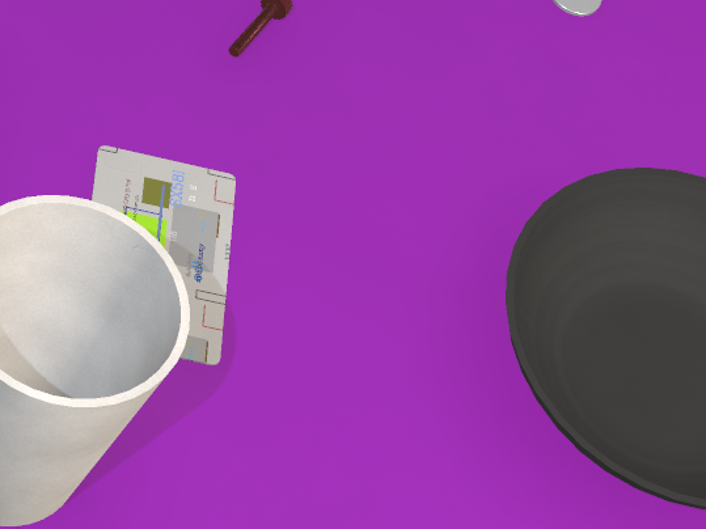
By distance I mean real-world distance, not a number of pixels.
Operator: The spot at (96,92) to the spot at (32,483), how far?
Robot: roughly 0.2 metres
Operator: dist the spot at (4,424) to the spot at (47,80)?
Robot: roughly 0.214 metres
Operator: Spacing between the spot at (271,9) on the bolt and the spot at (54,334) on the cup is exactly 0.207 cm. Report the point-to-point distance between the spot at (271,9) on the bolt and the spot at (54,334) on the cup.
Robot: Roughly 0.207 metres. The 0.207 cm figure must have the wrong number or unit.
